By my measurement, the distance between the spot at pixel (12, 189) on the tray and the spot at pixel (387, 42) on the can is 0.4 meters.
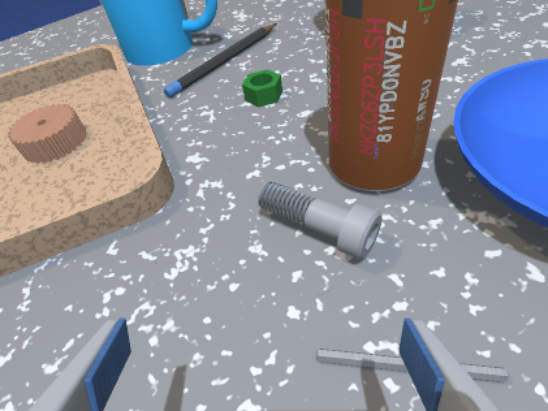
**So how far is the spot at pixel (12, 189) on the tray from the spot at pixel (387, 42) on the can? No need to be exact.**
Straight line: 0.4 meters.

